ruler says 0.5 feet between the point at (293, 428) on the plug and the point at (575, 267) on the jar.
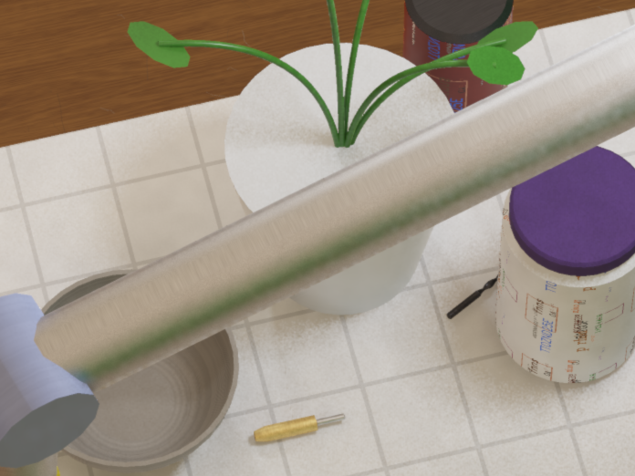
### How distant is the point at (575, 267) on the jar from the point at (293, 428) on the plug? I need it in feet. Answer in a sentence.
The 3D distance between the point at (293, 428) on the plug and the point at (575, 267) on the jar comes to 0.5 feet.

